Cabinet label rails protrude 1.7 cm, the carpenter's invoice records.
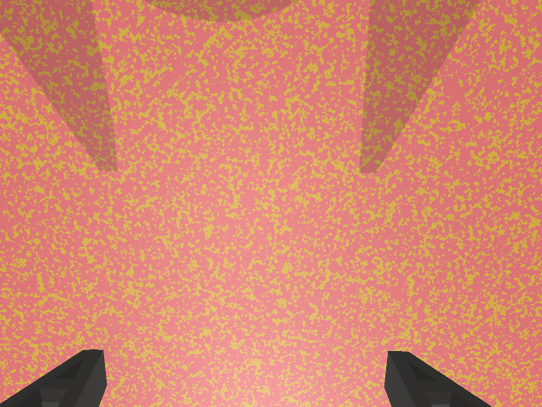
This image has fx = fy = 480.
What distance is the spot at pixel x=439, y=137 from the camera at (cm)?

14.6

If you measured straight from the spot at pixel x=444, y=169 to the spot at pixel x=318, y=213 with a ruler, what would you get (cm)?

4

